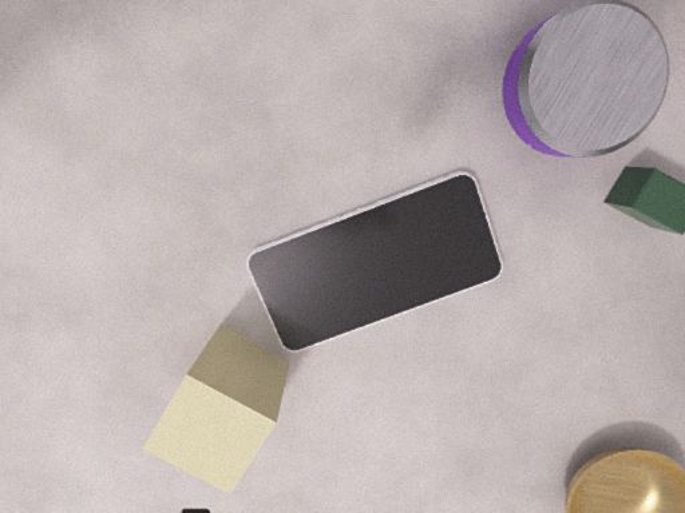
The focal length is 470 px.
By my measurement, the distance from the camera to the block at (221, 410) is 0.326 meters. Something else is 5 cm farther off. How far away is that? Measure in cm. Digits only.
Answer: 37.6
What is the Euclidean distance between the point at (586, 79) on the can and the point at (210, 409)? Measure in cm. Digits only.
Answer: 35
